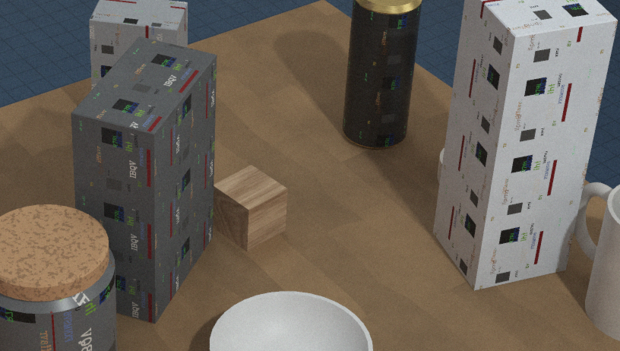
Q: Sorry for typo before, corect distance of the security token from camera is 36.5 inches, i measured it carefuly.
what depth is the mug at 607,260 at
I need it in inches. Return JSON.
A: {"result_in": 39.6}
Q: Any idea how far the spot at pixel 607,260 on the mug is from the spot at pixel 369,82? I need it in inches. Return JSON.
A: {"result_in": 9.9}
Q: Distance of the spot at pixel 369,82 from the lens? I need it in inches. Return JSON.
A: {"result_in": 45.5}
